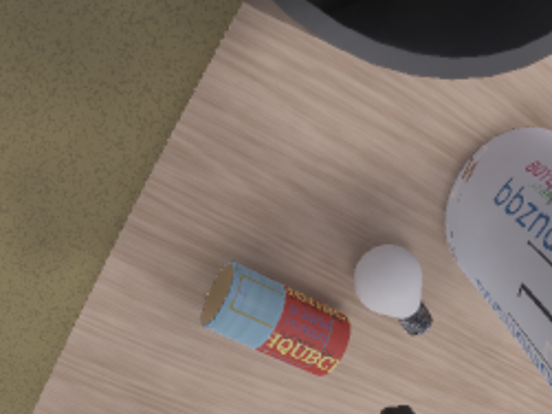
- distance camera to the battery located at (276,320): 7.6 in.
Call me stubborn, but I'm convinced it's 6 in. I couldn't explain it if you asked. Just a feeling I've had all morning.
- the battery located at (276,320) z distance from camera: 7.6 in.
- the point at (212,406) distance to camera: 9.3 in.
